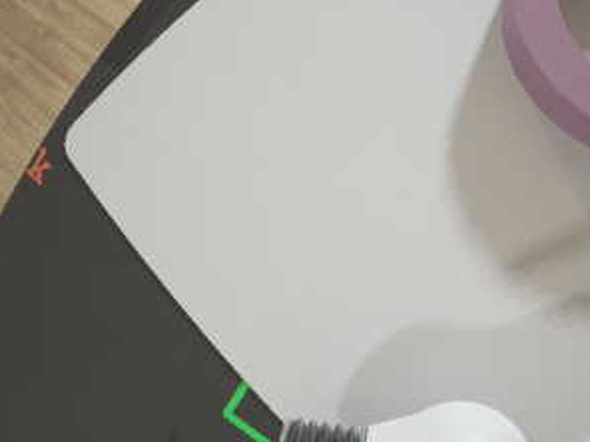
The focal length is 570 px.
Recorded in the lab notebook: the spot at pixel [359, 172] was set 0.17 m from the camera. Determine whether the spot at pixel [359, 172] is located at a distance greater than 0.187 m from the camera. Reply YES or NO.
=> NO
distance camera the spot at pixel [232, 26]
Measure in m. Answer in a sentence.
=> In camera coordinates, the spot at pixel [232, 26] has a depth of 0.186 m.
